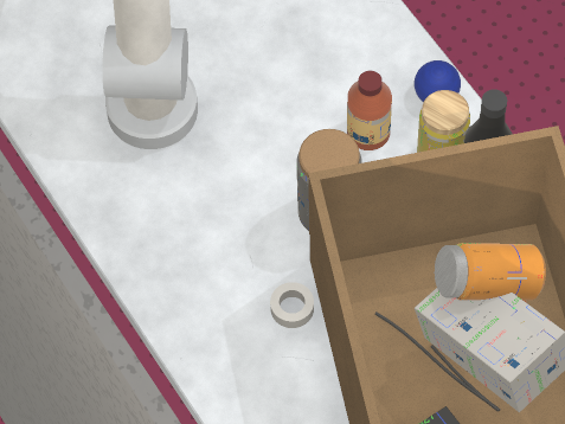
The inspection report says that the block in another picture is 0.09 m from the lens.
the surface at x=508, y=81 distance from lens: 3.6 m
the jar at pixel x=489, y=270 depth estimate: 2.4 m
